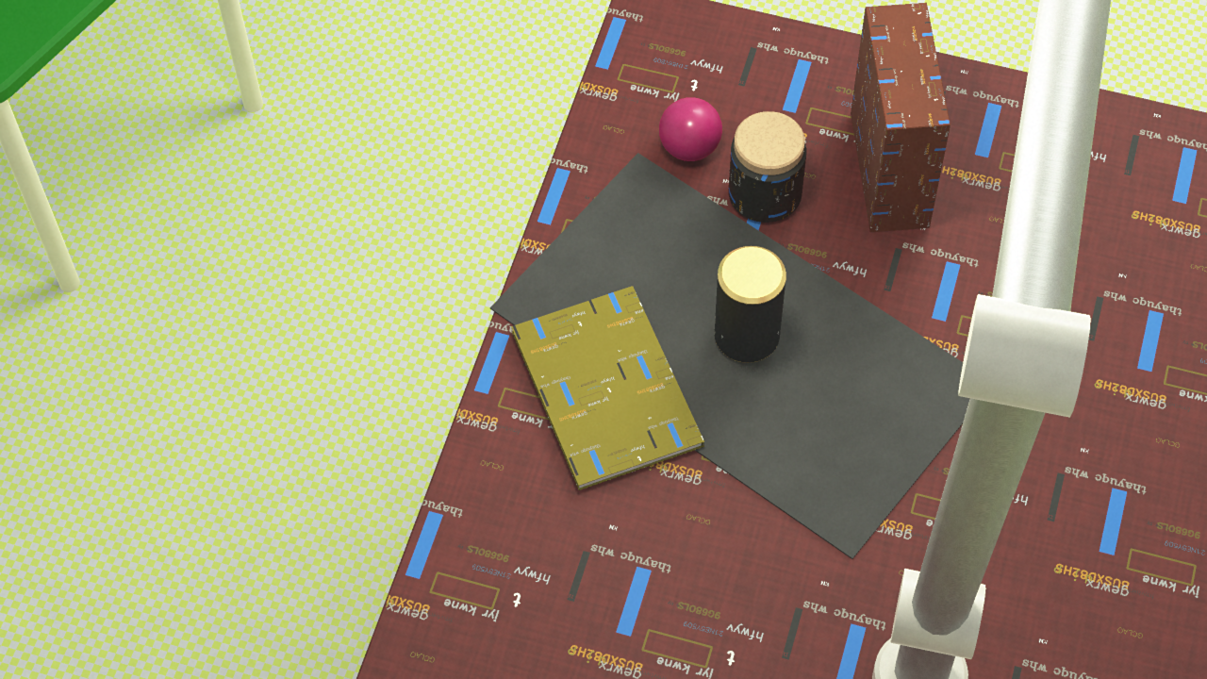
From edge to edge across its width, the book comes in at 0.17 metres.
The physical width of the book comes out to 0.17 metres.
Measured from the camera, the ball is 3.03 metres away.
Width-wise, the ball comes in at 0.08 metres.
